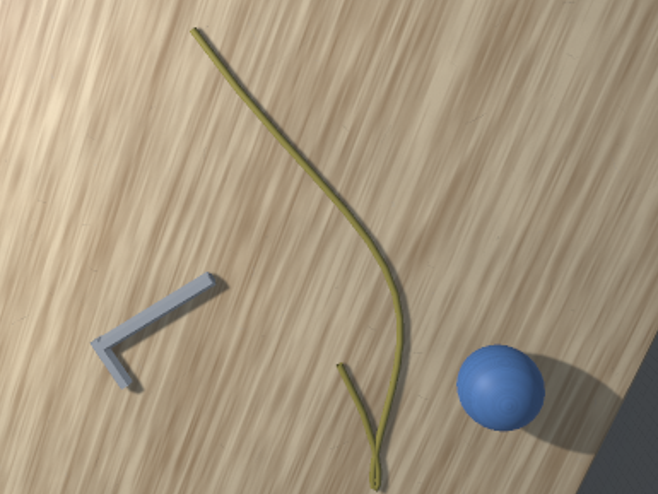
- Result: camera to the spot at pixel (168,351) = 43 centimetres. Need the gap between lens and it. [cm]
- 43 centimetres
